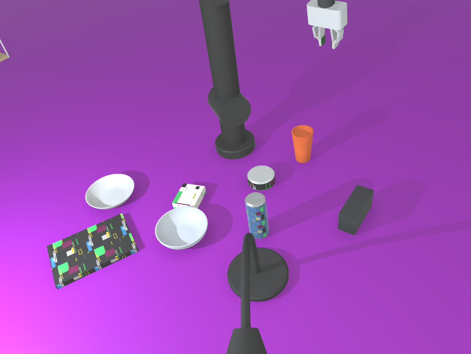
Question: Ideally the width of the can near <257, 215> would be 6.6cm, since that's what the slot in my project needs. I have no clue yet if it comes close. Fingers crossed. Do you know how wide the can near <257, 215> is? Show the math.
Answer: Distance ≈ 106.3 cm
Opposite edges: (247, 217), (266, 214)
Span in the image = √((266 - 247)² + (217 - 214)²) = 19 px
Focal length ≈ 410 px
Real span = distance · span in the image / focal length = 106.3 · 19 / 410 = 4.9 cm
